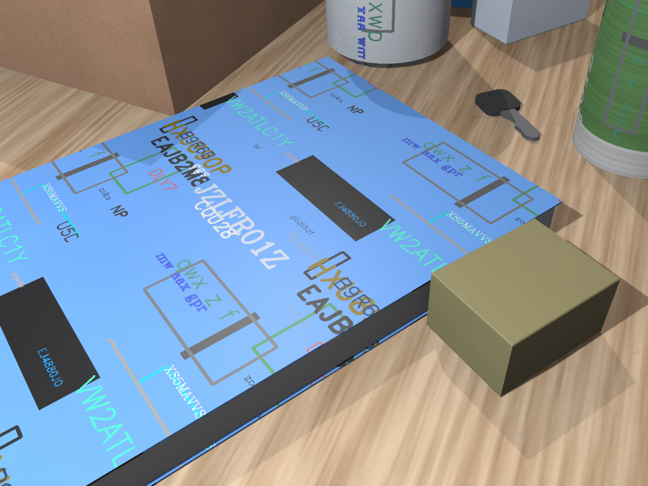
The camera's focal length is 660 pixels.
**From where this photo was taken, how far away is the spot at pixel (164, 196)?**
about 28.8 cm

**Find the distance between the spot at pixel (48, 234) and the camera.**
about 27.3 cm

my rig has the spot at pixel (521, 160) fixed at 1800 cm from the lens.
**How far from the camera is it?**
1800 cm can't be right. It looks like about 32.9 cm.

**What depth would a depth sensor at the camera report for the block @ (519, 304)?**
about 22.2 cm

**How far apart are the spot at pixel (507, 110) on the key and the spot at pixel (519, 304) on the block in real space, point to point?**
about 16.8 cm

